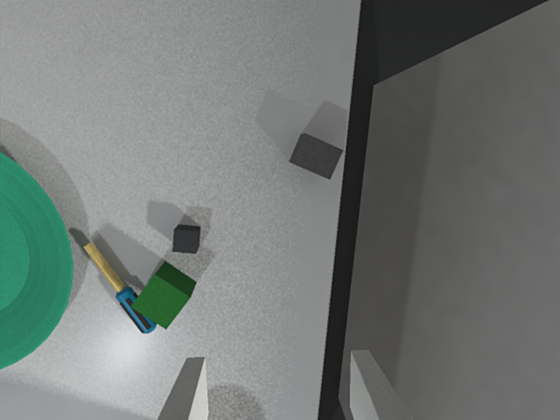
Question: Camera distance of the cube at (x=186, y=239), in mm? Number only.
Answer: 348

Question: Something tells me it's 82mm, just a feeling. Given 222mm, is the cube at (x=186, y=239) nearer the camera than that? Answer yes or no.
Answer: no

